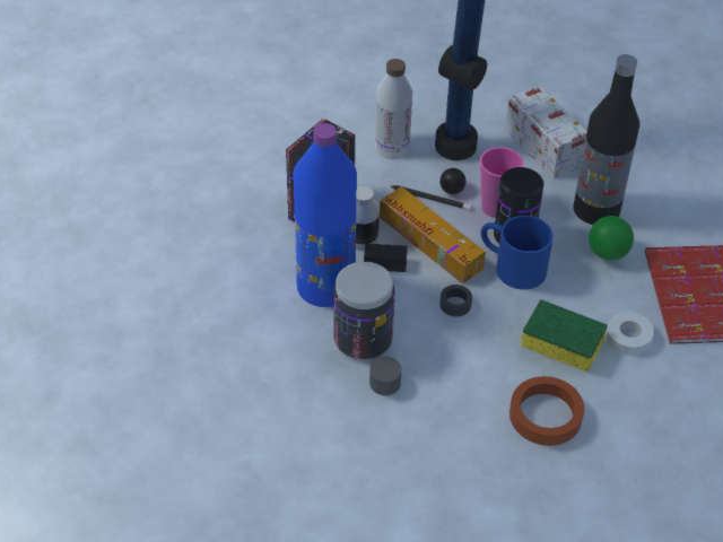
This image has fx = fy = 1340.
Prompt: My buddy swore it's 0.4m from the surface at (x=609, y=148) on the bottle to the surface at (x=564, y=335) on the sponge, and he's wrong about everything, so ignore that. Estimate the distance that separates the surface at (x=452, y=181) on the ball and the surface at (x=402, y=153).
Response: 0.12m

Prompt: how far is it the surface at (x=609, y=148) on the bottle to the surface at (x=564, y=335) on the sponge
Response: 0.3m

